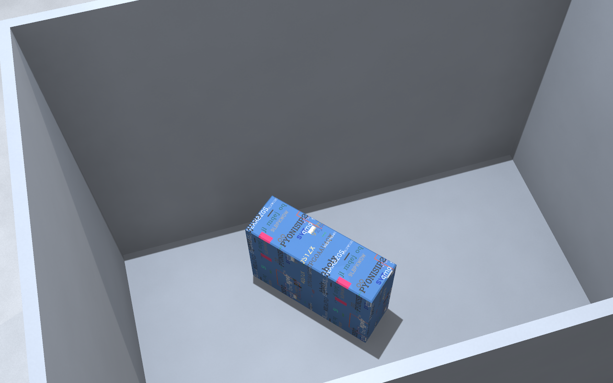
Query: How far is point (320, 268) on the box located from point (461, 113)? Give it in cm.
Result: 14.4 cm
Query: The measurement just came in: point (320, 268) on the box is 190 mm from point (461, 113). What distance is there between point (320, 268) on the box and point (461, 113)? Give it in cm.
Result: 19 cm
